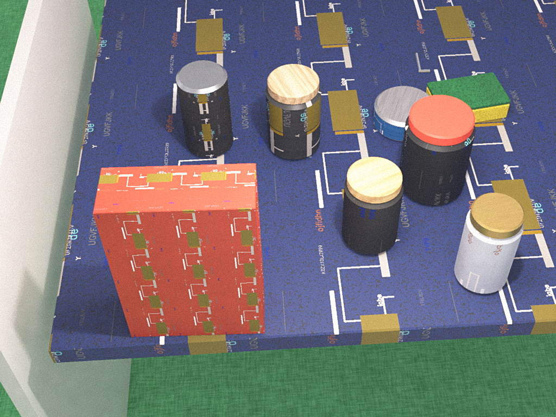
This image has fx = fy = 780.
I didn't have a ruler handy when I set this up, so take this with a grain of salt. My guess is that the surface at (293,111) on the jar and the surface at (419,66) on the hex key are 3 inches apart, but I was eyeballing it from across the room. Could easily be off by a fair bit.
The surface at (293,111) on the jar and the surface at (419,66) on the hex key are 11.3 inches apart.
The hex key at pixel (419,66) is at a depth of 46.3 inches.
